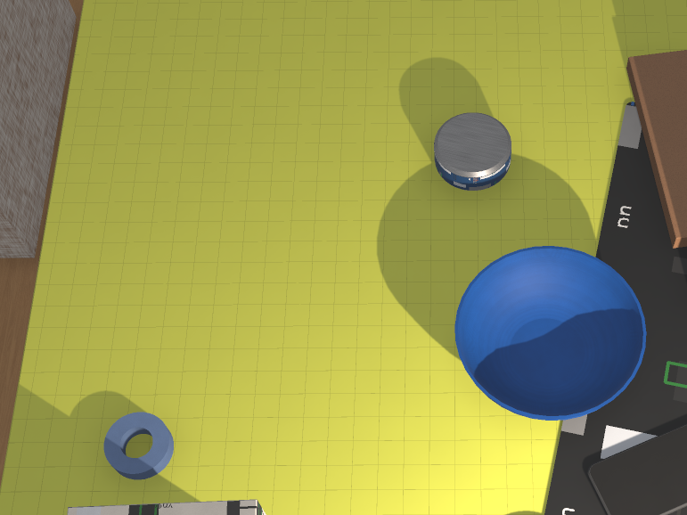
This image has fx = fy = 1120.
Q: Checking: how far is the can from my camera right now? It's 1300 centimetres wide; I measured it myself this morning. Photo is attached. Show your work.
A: 1300 centimetres can't be right, so I'll go by the picture.
Real span: about 8.3 cm
Edges: (434, 151), (511, 151)
Apparent span = 511 - 434 = 77 px
Distance from the camera = focal length * real span / apparent span = 1120 * 8.3 / 77 = 120.7 cm
